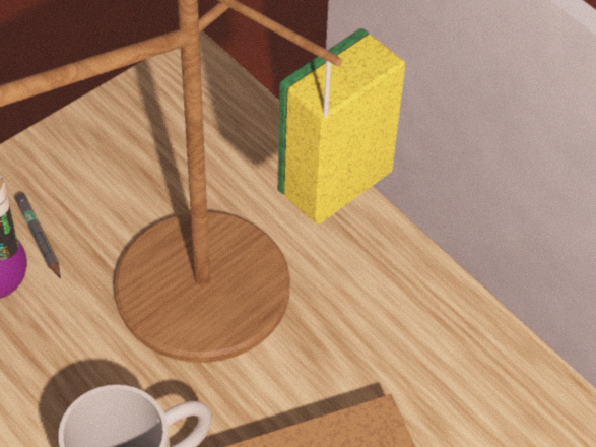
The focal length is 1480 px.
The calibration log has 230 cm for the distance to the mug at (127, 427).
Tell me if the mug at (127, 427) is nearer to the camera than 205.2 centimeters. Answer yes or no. no
